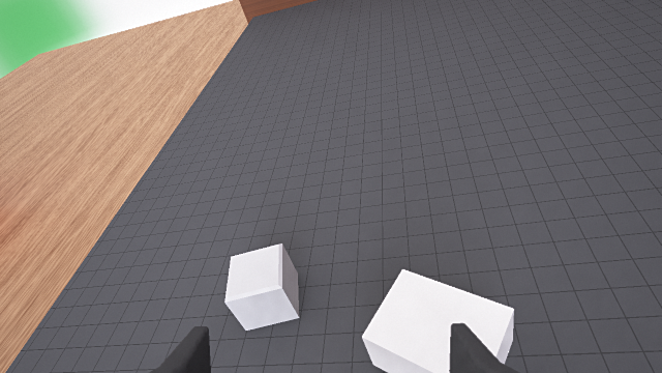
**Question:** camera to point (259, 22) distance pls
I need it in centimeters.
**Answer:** 60

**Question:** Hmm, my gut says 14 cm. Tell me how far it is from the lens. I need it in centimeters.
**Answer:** 60

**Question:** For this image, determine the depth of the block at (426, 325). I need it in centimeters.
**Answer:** 15

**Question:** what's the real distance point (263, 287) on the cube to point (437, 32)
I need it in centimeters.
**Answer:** 33

